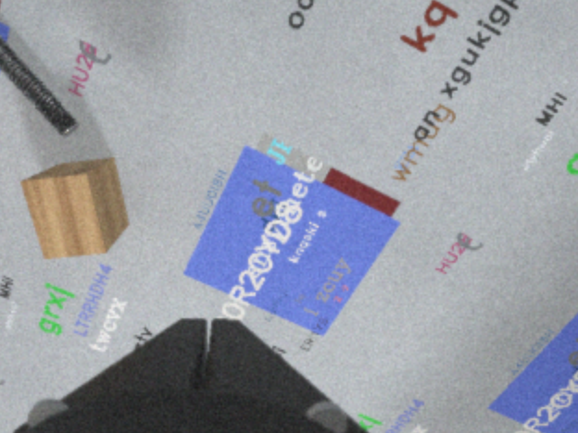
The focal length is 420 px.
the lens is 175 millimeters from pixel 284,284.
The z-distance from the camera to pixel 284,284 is 175 millimeters.
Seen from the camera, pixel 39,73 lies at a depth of 141 millimeters.
